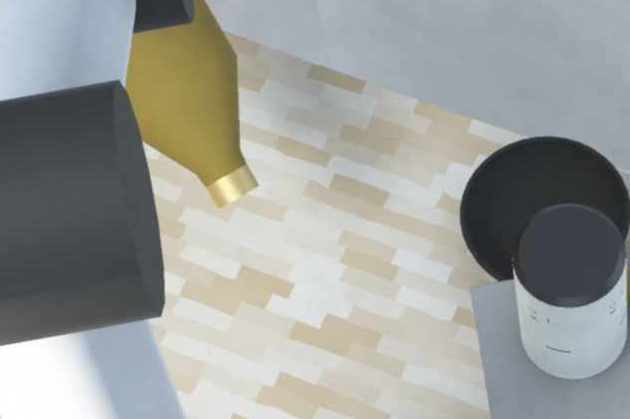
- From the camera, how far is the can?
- about 1.31 meters
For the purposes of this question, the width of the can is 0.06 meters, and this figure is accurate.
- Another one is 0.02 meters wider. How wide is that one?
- 0.08 meters
